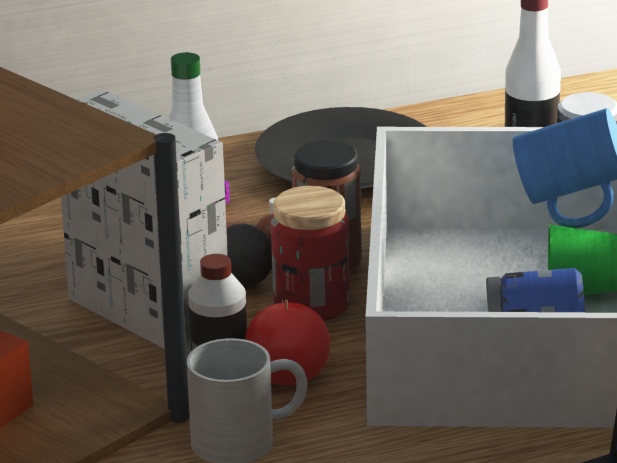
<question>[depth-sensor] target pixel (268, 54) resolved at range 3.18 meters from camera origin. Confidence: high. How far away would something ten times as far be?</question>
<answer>That comes to 31.8 meters.</answer>
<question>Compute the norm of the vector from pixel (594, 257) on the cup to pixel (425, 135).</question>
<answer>0.25 meters</answer>
